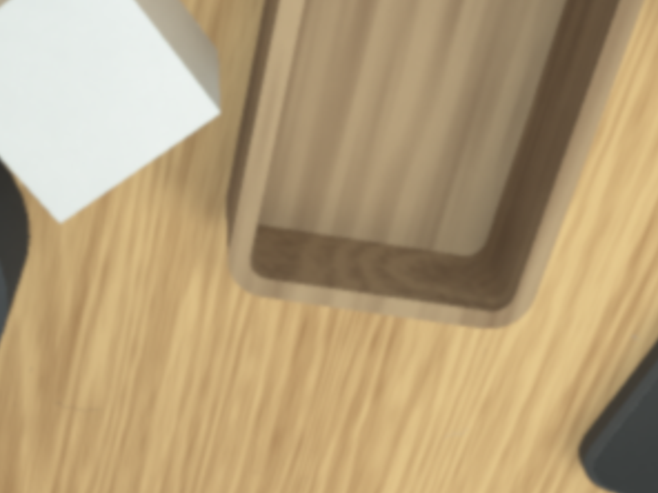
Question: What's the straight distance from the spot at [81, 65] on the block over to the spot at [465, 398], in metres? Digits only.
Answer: 0.134

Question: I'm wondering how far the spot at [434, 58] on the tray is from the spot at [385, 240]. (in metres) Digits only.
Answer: 0.042

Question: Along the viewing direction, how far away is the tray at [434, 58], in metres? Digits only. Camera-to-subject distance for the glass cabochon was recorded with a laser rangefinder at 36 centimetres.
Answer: 0.215

